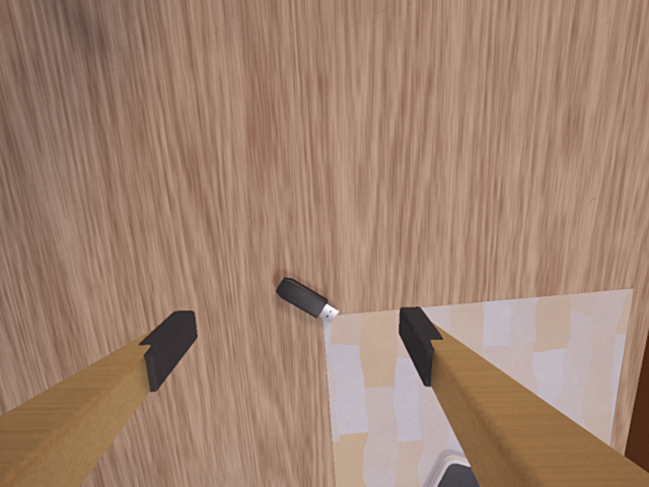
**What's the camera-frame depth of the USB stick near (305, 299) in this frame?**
0.237m

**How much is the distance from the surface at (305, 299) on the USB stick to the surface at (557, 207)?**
0.215m

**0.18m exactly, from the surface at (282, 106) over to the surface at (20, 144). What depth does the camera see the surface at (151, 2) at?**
0.192m

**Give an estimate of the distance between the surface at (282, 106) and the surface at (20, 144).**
0.18m

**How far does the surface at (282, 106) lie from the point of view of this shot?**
0.209m

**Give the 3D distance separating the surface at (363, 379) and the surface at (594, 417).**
0.223m

